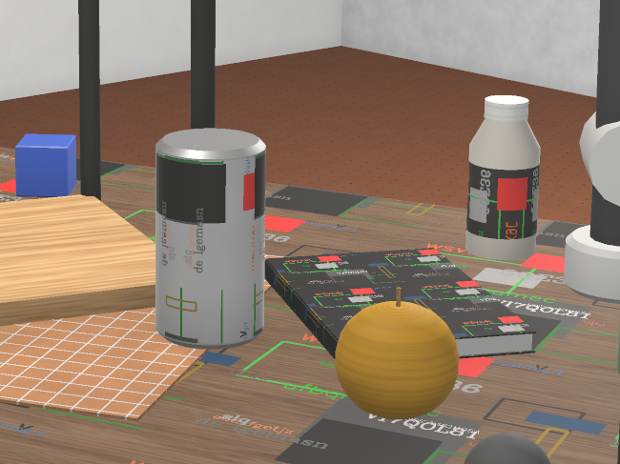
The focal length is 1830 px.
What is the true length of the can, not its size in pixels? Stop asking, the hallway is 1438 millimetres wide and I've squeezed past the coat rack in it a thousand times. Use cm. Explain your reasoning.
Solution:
Depth ≈ 109.5 cm
Edge pixels: (210, 129), (210, 349)
Size in the image = 349 - 129 = 220 px
Real size = depth × size in the image / focal length = 109.5 × 220 / 1830 = 13.2 cm
